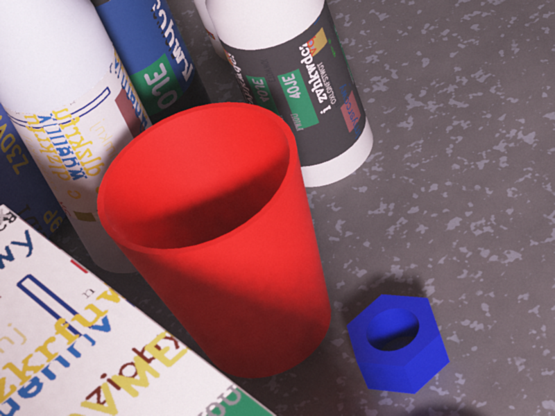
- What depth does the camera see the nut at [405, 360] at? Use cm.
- 61.8 centimeters
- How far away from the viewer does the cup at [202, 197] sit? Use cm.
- 67.2 centimeters
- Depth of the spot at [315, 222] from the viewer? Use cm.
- 72.3 centimeters
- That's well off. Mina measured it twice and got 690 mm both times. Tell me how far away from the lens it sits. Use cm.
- 69 centimeters
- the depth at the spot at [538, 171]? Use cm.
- 66.9 centimeters
